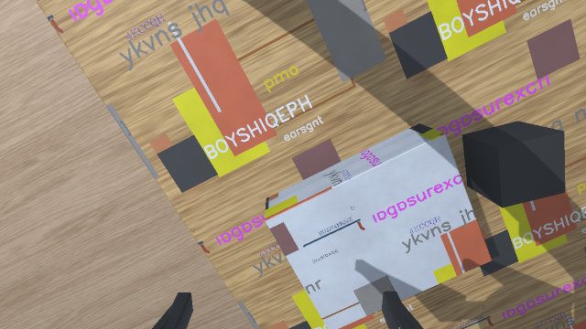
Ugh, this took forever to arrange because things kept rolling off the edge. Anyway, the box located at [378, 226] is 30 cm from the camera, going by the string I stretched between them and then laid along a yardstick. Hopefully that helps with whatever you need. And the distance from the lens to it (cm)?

30 cm

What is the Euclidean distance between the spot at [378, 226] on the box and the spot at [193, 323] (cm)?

109 cm

